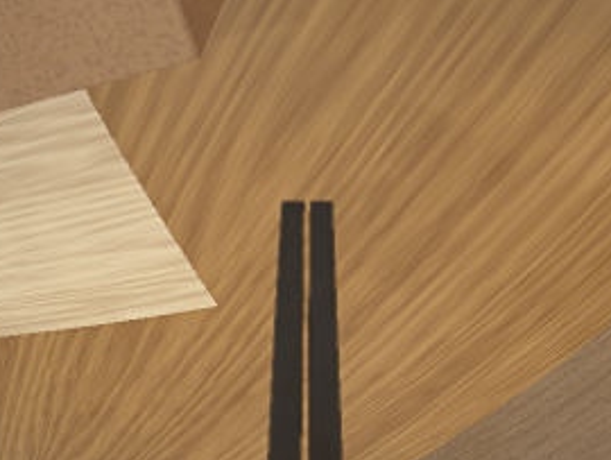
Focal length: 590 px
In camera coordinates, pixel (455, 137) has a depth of 201 millimeters.
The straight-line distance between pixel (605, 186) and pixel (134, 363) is 247 millimeters.
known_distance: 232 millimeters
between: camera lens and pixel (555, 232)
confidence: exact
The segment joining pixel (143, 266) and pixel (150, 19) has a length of 152 millimeters.
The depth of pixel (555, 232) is 232 millimeters.
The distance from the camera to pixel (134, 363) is 305 millimeters.
